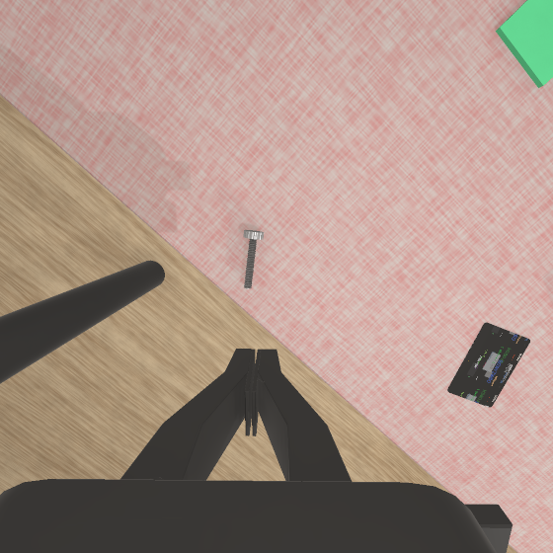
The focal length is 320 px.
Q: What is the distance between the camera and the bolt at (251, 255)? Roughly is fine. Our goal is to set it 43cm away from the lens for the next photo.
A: roughly 31cm
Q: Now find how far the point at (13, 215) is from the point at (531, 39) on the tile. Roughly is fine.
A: roughly 129cm
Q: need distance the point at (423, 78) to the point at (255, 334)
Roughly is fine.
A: roughly 91cm
